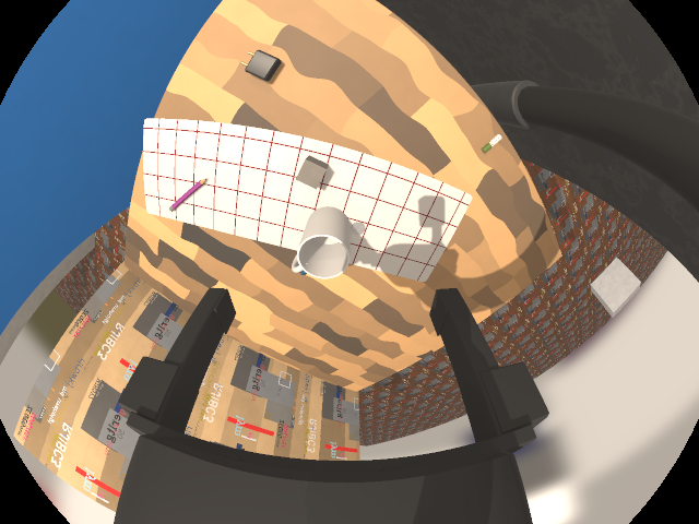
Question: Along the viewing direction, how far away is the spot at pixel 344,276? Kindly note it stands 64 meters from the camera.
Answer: About 0.483 meters, going by the photo. Is 64 meters a typo?

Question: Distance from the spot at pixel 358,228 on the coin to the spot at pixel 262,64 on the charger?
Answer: Roughly 0.315 meters in a straight line.

